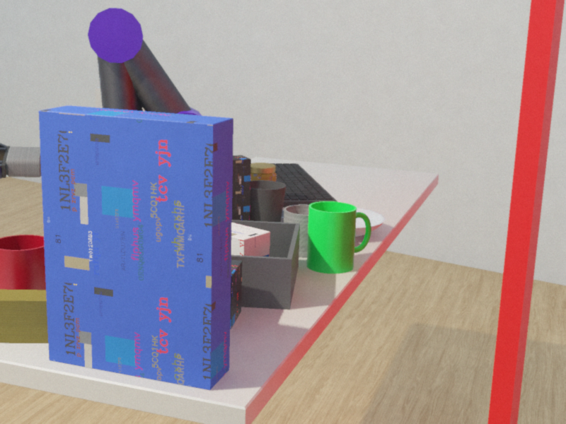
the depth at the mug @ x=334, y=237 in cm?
Along the camera's viewing axis, the mug @ x=334, y=237 is 130.1 centimeters out.
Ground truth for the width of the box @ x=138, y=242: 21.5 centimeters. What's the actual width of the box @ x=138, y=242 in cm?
The span of the box @ x=138, y=242 from edge to edge is 21.5 centimeters.
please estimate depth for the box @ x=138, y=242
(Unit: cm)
The camera is separated from the box @ x=138, y=242 by 88.8 centimeters.
